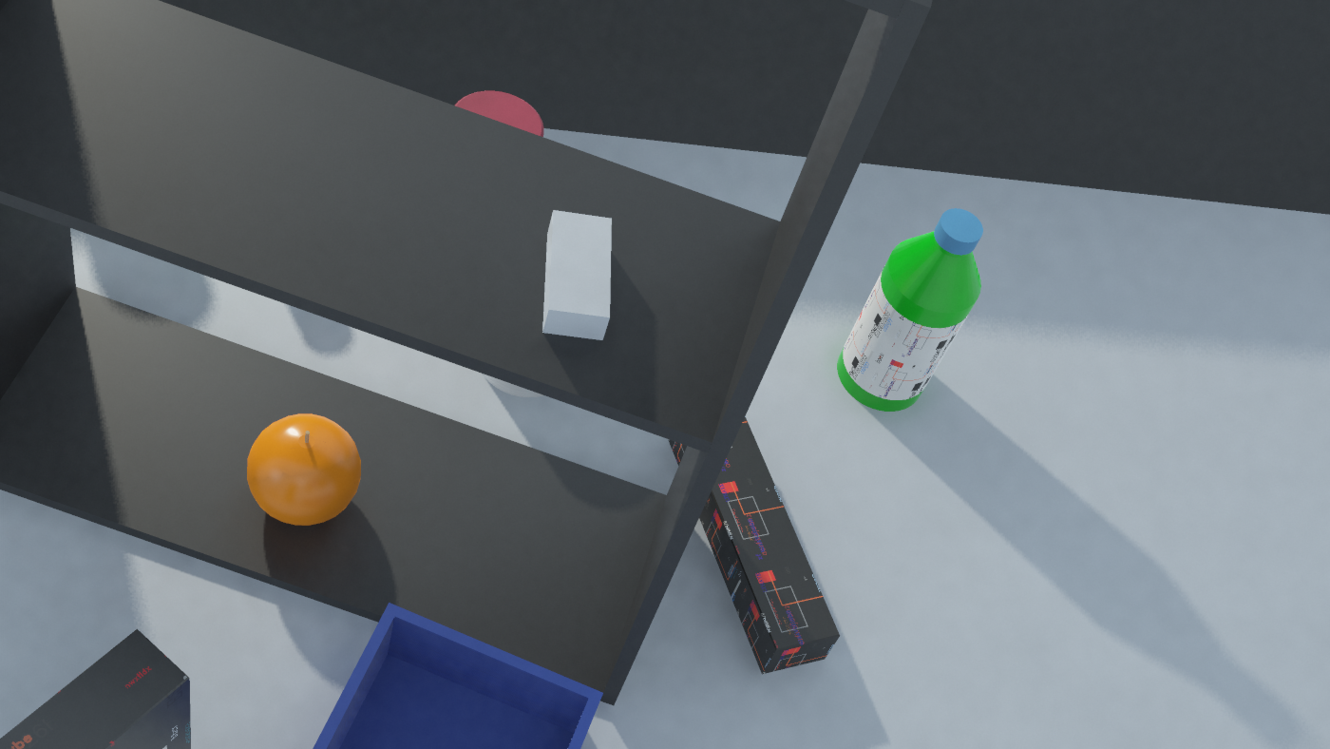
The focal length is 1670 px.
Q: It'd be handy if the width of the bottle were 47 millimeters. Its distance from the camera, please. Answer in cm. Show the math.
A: Real size ≈ 6.5 cm
Edges: (875, 286), (958, 331)
Size in the image = √((958 − 875)² + (331 − 286)²) = 94 px
Depth = focal length × real size / size in the image = 1670 × 6.5 / 94 = 115.5 cm
